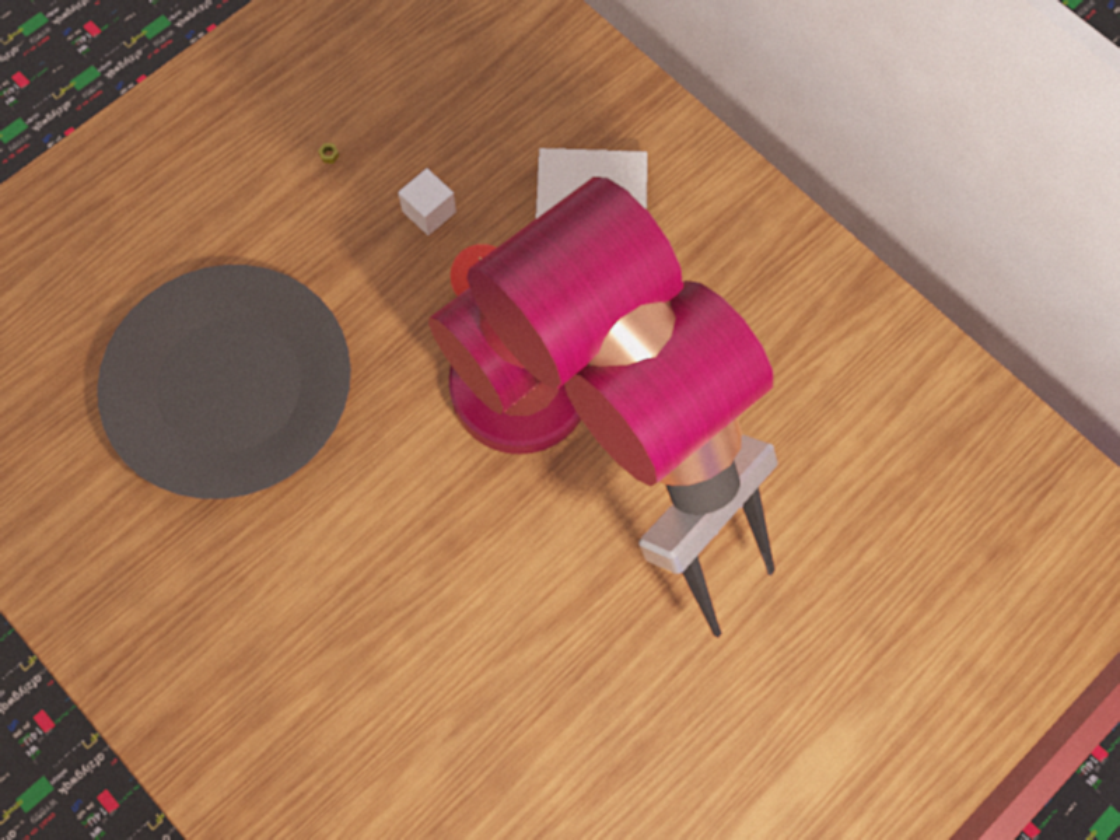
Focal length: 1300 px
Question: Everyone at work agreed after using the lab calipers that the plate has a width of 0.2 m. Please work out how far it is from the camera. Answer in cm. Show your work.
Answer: Real size = 20.0 cm (from the question)
Edge pixels: (102, 422), (344, 341)
Size in the image = √((344 − 102)² + (422 − 341)²) = 255 px
Distance from the camera = focal length × real size ÷ size in the image = 1300 × 20.0 ÷ 255 = 102.0 cm
